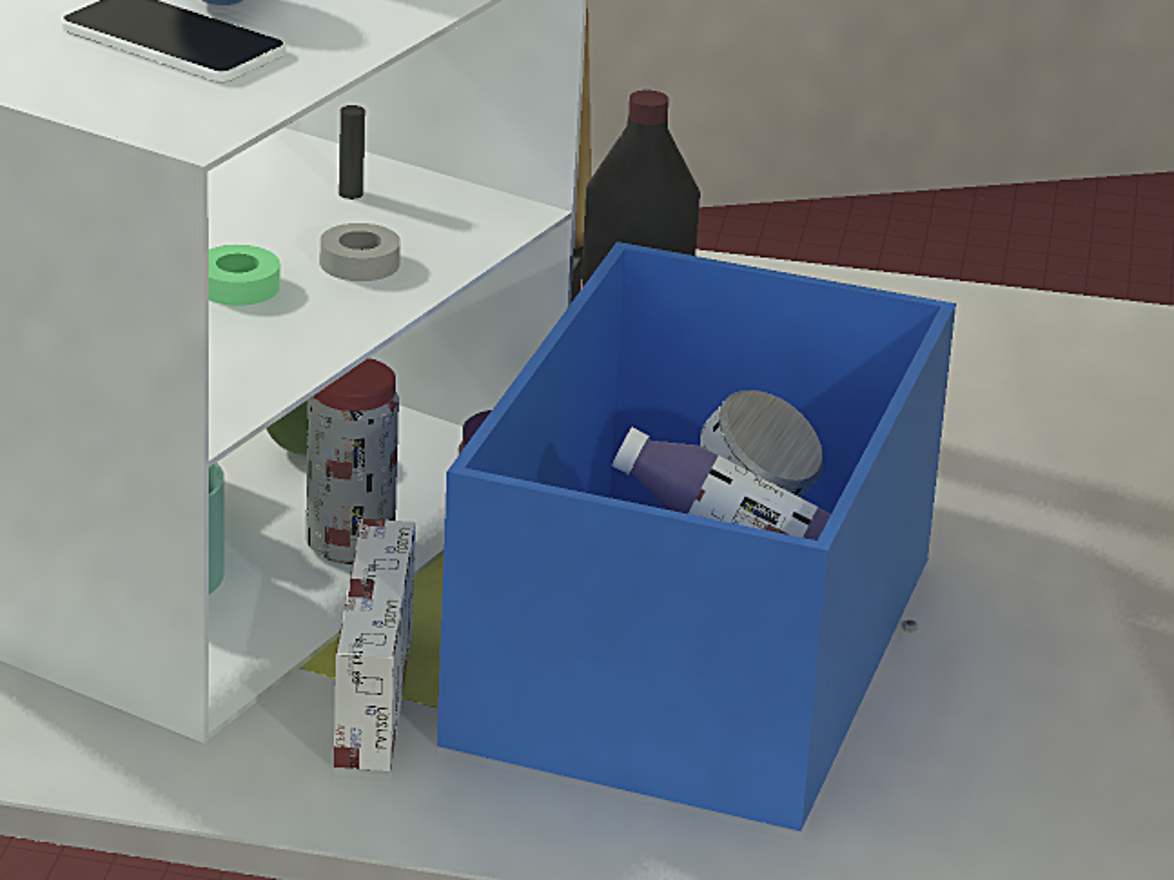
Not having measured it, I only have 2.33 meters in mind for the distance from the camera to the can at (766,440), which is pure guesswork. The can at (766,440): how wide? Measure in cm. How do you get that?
Depth ≈ 241.5 cm
Endpoints: (717, 410), (822, 464)
Size in pixels = sqrt((822 - 717)^2 + (464 - 410)^2) = 118 px
Focal length ≈ 3450 px
Physical size = depth * size in pixels / focal length = 241.5 * 118 / 3450 = 8.3 cm
